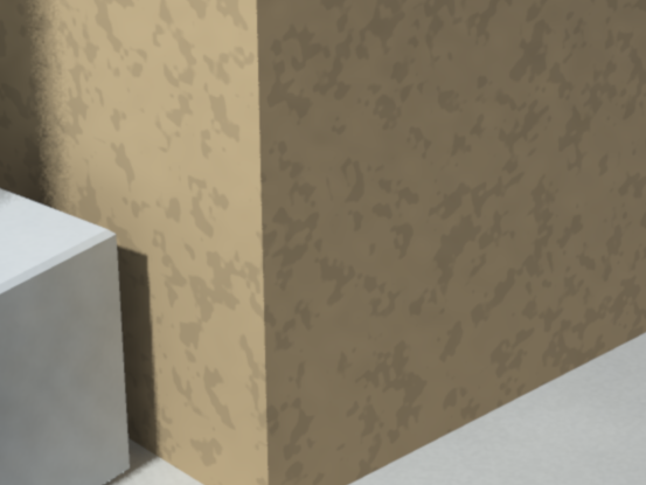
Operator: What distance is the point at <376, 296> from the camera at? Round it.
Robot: roughly 27 cm
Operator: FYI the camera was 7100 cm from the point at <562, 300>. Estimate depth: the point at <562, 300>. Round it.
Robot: About 30 cm, going by the photo. Is 7100 cm a typo?
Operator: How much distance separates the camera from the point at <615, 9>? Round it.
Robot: roughly 29 cm
